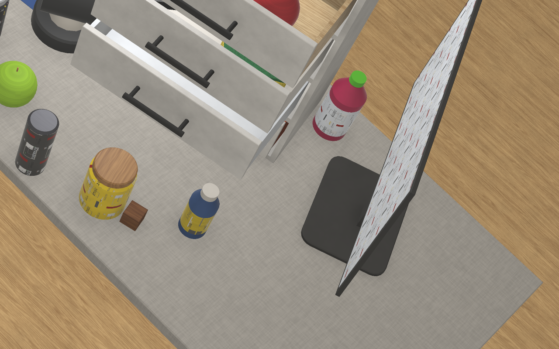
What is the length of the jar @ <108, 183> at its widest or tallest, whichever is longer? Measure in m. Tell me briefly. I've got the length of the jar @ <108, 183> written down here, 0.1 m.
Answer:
0.1 m, going by the figure you gave.
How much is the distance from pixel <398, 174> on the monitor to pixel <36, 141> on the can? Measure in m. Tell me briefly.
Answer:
It comes to 0.46 m.
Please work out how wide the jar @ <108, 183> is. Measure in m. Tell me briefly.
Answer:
0.06 m wide.
